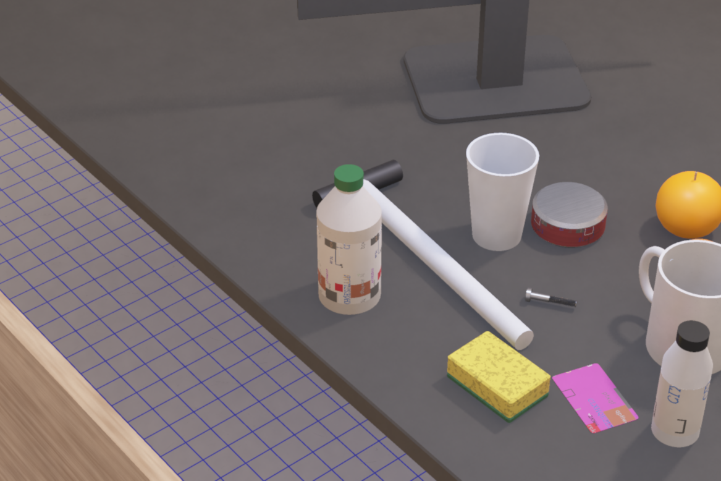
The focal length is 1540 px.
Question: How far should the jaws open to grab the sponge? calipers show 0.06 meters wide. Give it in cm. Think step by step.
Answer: Physical size = 6.0 cm, as given
So the width is 6.0 cm.
